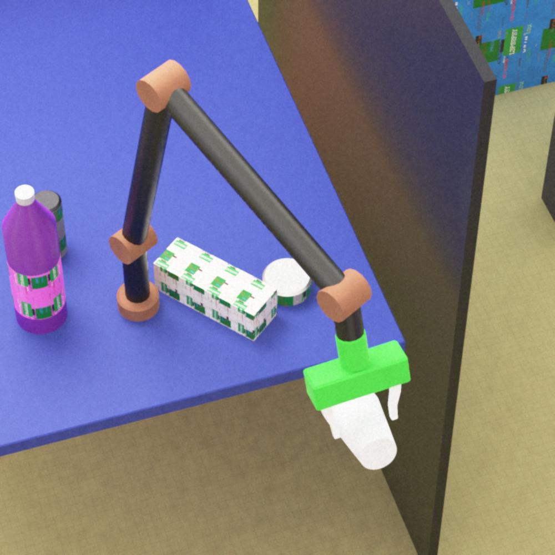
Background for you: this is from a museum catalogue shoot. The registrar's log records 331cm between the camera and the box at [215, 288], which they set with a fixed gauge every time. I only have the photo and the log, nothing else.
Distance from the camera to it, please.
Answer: 331cm.
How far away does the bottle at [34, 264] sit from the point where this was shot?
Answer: 319cm from the camera.
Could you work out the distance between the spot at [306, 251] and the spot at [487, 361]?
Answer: It comes to 151cm.
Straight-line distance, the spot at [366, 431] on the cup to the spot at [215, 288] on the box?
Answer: 46cm
